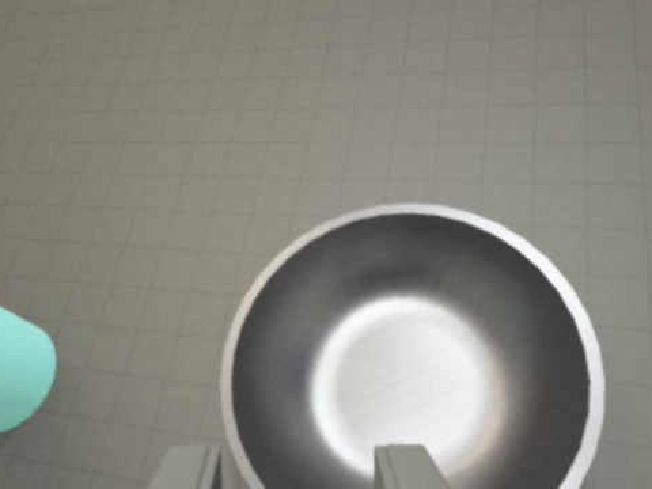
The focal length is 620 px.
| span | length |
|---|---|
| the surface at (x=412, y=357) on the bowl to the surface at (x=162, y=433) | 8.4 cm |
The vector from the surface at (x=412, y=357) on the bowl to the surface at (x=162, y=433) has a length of 8.4 cm.
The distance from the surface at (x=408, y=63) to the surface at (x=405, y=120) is 2.8 cm.
